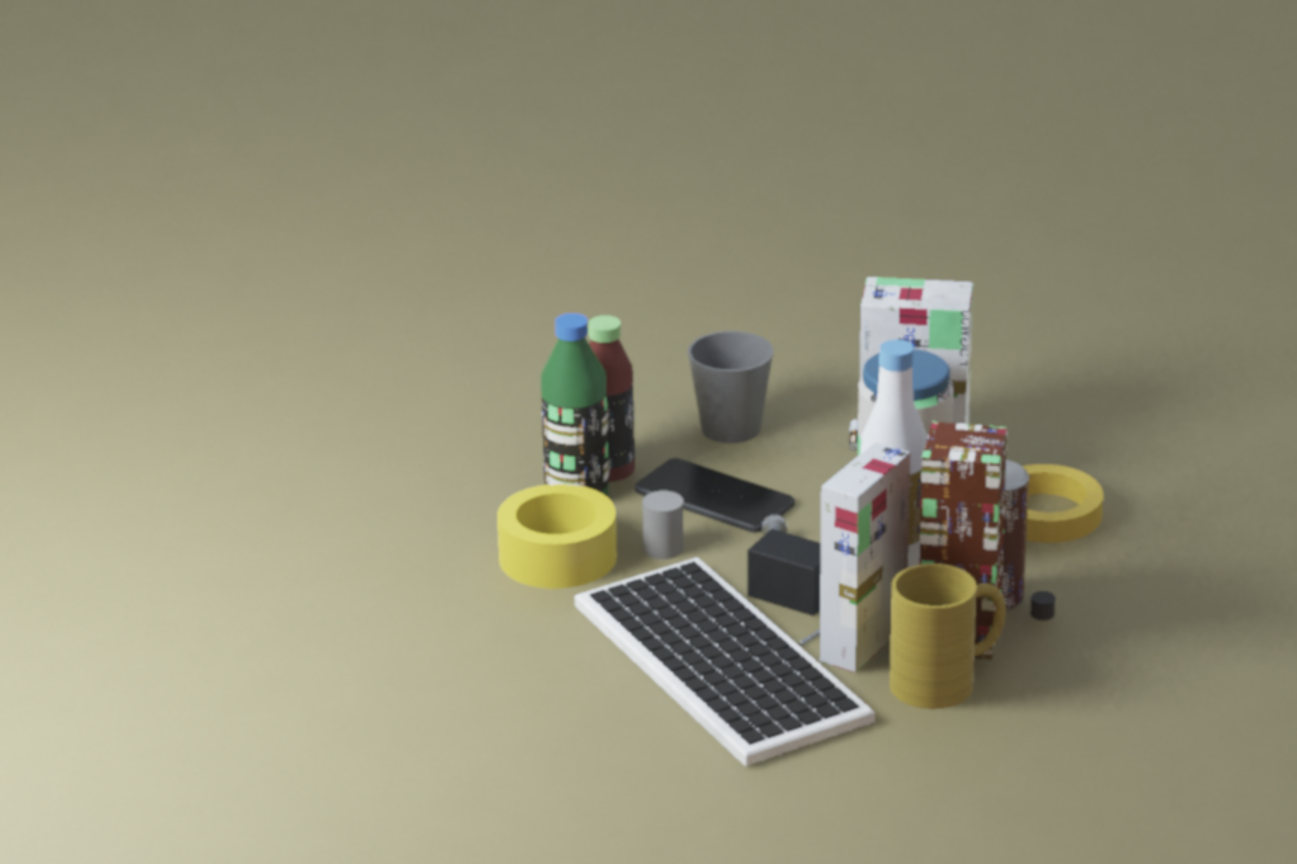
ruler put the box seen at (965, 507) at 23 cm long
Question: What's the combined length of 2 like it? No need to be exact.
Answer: 46 cm.

